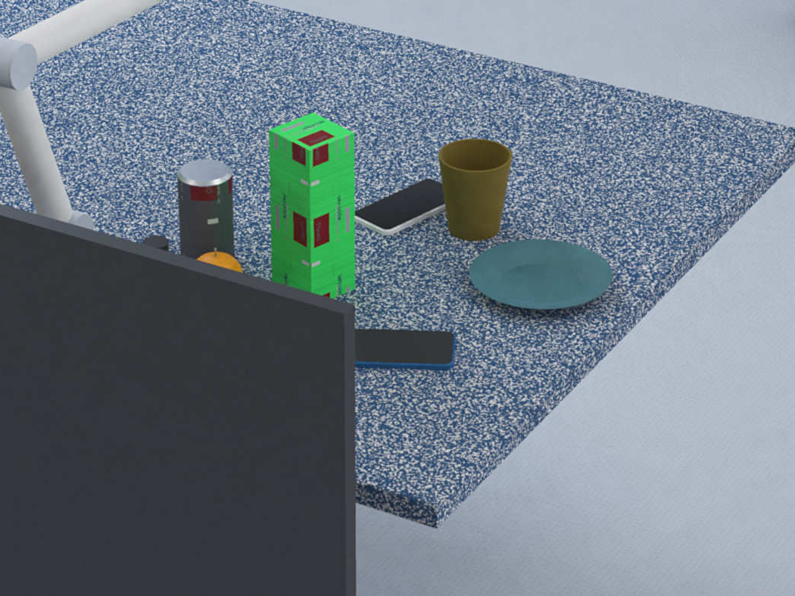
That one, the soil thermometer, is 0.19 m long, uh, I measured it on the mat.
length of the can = 0.11 m.
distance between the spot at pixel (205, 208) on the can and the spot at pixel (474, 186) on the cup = 0.33 m.
